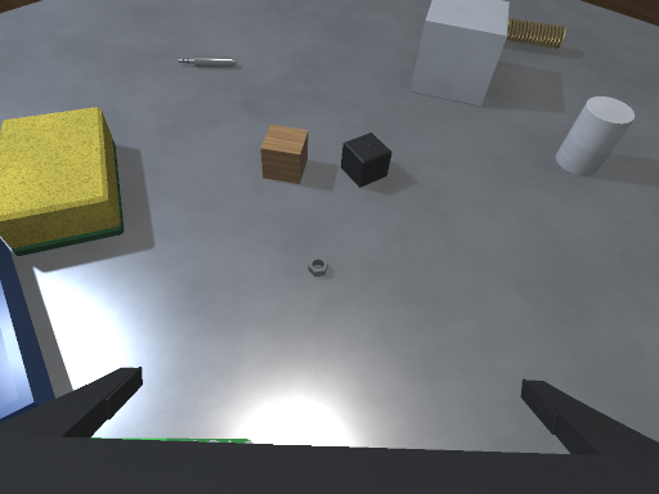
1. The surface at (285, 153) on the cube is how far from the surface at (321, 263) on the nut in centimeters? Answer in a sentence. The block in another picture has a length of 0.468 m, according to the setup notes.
The straight-line distance between the surface at (321, 263) on the nut and the surface at (285, 153) on the cube is 7.4 centimeters.
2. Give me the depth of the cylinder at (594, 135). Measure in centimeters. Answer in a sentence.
In camera coordinates, the cylinder at (594, 135) has a depth of 28.6 centimeters.
